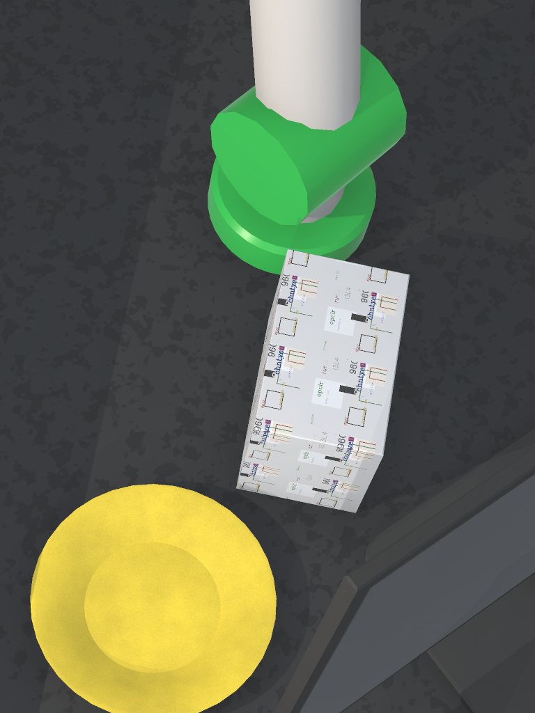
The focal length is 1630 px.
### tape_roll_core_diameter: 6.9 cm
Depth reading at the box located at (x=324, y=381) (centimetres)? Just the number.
102.2

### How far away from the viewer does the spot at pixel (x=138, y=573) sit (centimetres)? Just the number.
104.8

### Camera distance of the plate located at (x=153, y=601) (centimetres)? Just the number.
104.1

